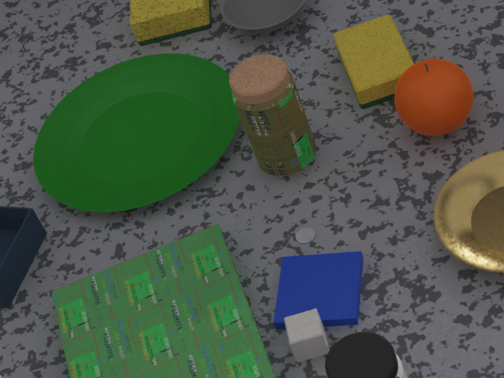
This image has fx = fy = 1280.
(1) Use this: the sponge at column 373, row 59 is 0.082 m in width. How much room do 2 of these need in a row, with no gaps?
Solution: 0.164 m
